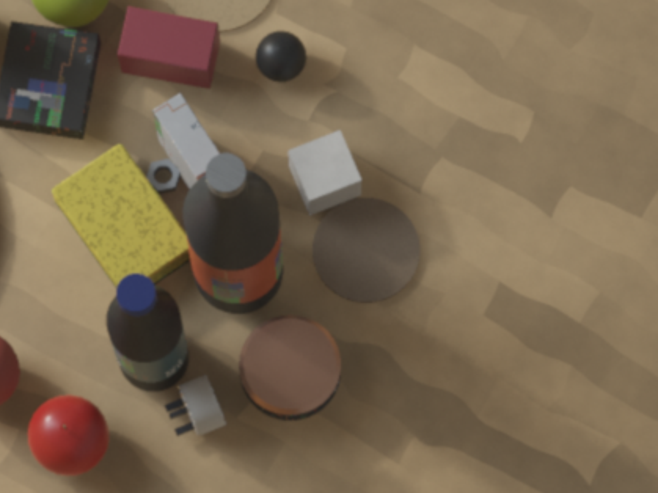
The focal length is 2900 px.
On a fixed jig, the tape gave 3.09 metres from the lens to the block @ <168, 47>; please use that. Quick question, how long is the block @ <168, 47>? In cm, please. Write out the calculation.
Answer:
Distance ≈ 309.0 cm (from the question)
Edge pixels: (122, 39), (216, 56)
Size in the image = sqrt((216 - 122)^2 + (56 - 39)^2) = 96 px
Physical size = distance * size in the image / focal length = 309.0 * 96 / 2900 = 10.2 cm
